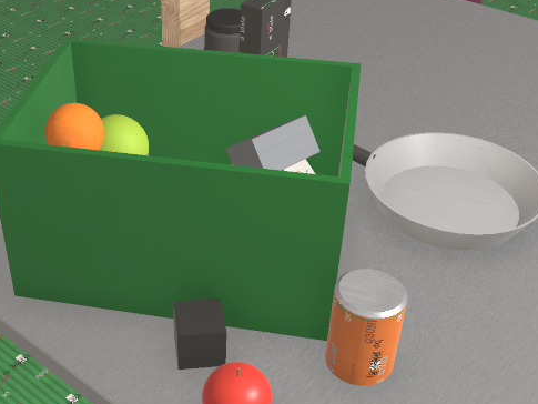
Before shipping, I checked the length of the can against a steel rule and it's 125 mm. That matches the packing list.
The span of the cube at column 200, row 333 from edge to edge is 54 mm.
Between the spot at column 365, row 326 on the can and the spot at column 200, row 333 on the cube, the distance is 173 mm.
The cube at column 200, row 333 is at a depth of 864 mm.
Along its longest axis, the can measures 125 mm.
